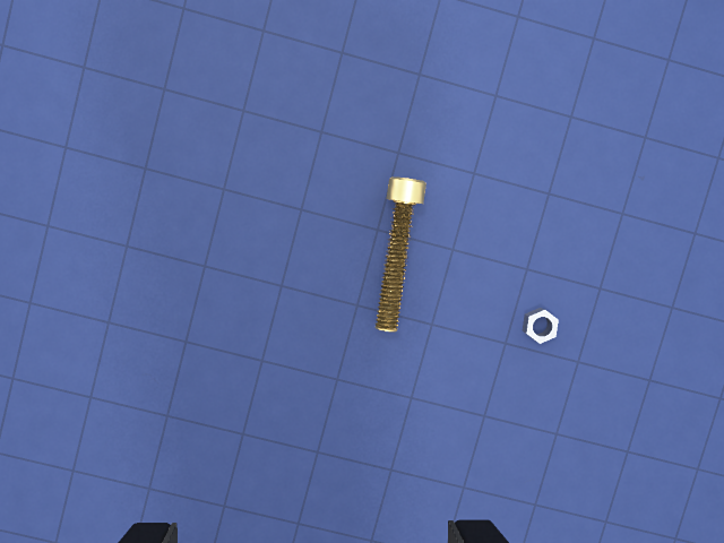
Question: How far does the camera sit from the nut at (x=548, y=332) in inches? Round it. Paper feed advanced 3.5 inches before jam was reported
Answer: 13 inches

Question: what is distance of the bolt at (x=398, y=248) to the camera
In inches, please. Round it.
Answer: 12 inches

